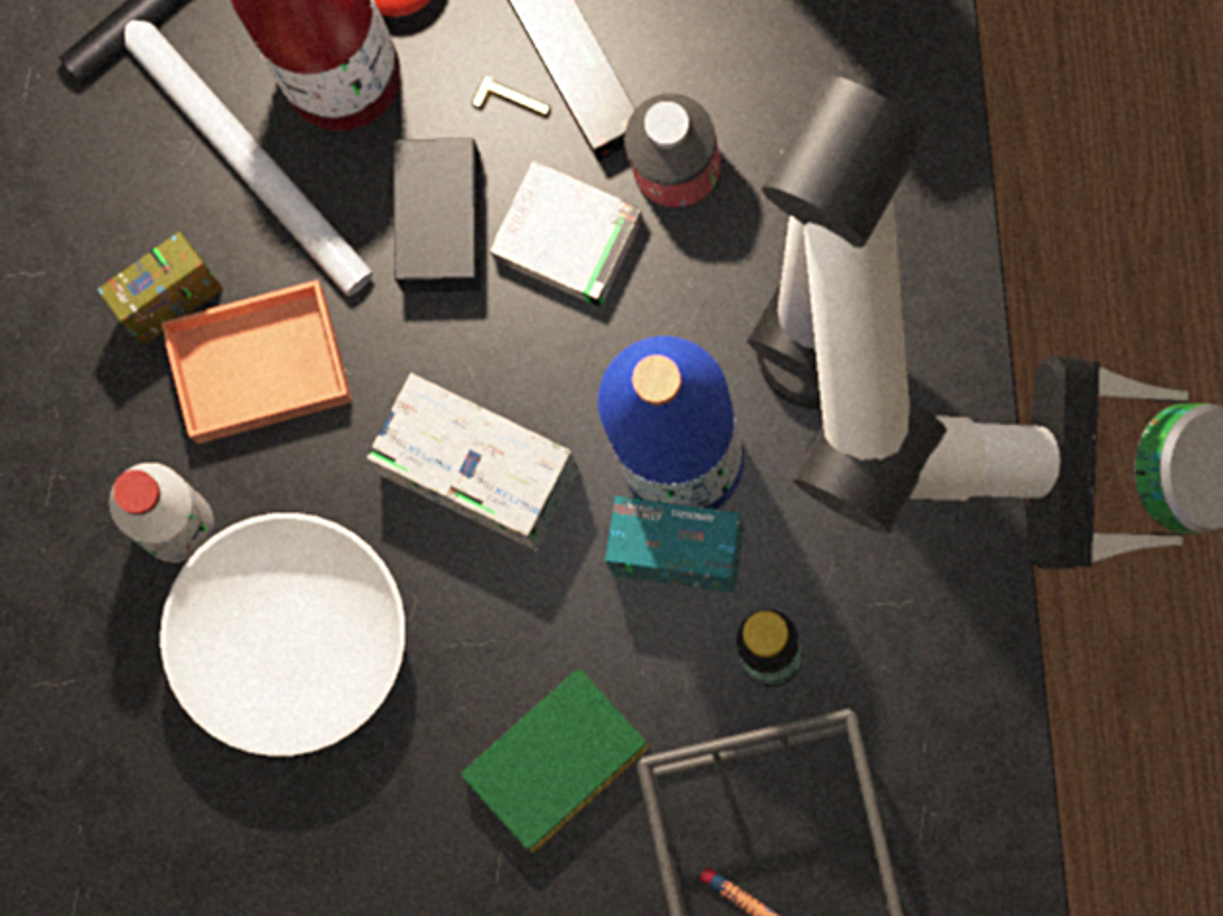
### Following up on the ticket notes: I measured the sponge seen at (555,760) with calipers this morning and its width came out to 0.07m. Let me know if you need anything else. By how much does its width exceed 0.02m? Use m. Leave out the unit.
0.05

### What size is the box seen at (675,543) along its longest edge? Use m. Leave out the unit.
0.09

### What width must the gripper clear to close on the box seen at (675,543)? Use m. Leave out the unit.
0.05

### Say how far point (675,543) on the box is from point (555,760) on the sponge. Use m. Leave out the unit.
0.17

